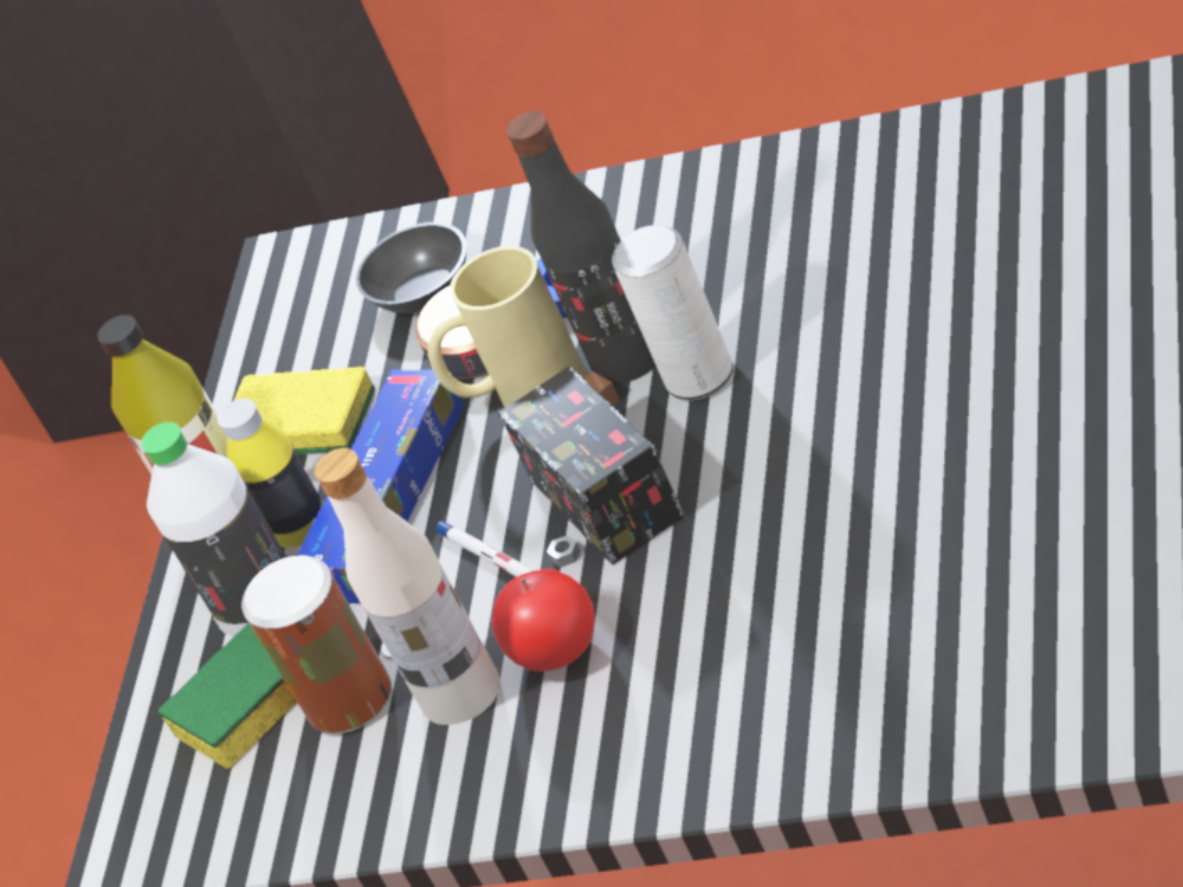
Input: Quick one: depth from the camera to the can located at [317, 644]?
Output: 215 centimetres
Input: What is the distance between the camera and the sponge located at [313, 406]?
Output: 244 centimetres
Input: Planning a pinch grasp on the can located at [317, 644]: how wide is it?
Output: 6 centimetres
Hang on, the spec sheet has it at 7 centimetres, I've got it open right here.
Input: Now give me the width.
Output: 7 centimetres
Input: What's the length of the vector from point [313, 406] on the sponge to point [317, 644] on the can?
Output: 37 centimetres
